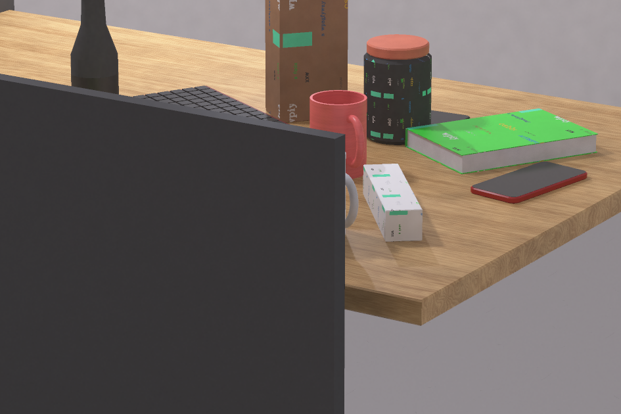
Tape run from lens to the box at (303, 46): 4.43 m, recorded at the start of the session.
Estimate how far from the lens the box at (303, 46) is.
4.43 m
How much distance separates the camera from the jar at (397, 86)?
4.29 m
